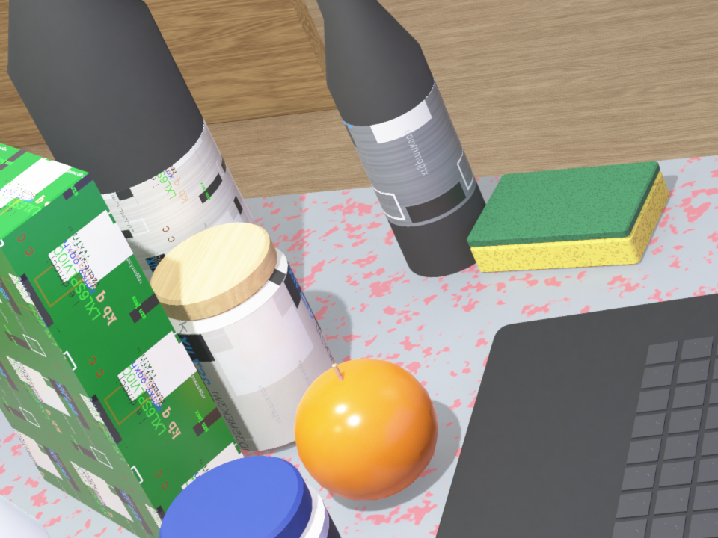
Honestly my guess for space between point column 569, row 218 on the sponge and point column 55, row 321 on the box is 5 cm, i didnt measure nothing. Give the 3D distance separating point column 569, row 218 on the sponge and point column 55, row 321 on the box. 33 cm
